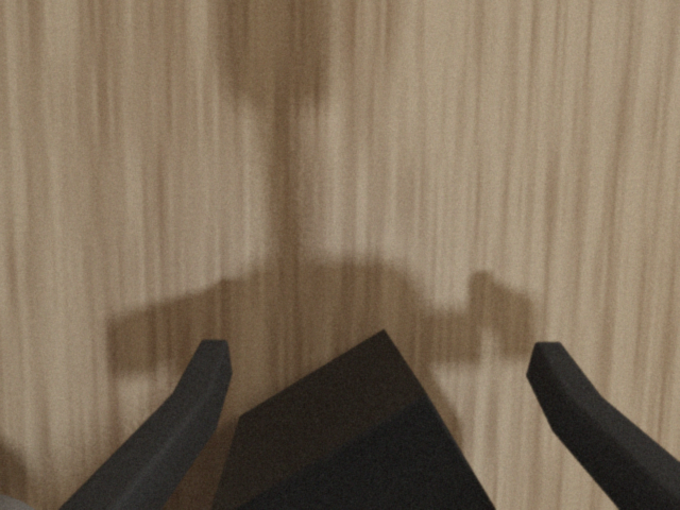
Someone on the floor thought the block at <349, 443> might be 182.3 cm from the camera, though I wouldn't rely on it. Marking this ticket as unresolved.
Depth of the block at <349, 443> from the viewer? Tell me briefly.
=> The depth is 10.2 cm.
